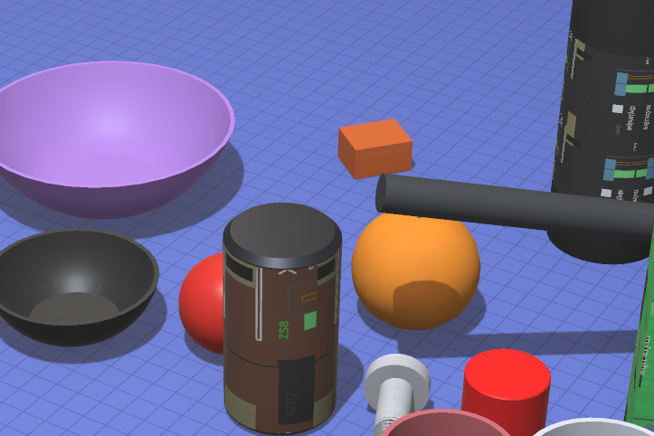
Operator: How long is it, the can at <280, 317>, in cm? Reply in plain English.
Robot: around 13.3 centimeters
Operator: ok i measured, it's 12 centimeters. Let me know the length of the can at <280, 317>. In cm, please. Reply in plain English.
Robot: 12 centimeters.
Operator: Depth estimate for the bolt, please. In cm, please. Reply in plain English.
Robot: Depth: 93.3 centimeters.
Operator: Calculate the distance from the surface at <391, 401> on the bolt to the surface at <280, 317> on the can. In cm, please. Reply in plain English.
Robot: Straight line: 7.7 centimeters.
